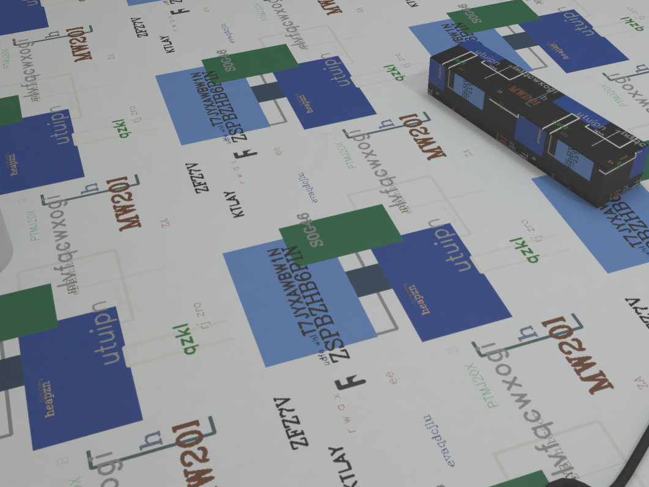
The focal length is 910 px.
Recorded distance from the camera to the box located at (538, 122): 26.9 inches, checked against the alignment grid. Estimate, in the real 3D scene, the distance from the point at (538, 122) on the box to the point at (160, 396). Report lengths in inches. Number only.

13.5

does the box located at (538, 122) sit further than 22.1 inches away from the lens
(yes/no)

Yes.

